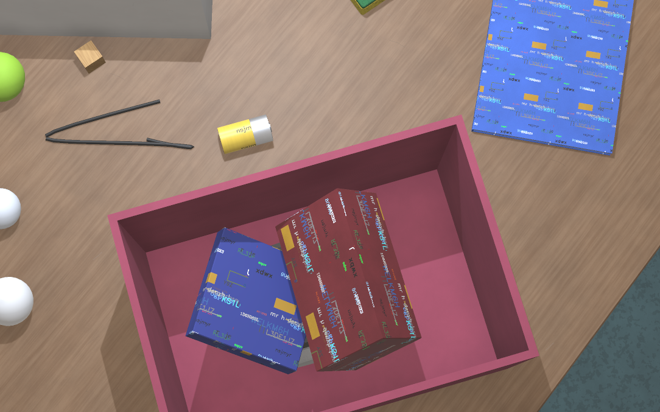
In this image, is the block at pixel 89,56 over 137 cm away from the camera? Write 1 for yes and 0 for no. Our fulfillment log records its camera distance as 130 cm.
0
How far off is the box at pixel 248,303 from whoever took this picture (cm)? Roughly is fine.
The box at pixel 248,303 has a depth from the camera of 116 cm.
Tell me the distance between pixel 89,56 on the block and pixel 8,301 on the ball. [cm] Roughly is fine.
A string stretched from pixel 89,56 on the block to pixel 8,301 on the ball would measure 27 cm.
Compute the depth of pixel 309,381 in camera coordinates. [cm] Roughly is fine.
The camera is separated from pixel 309,381 by 126 cm.
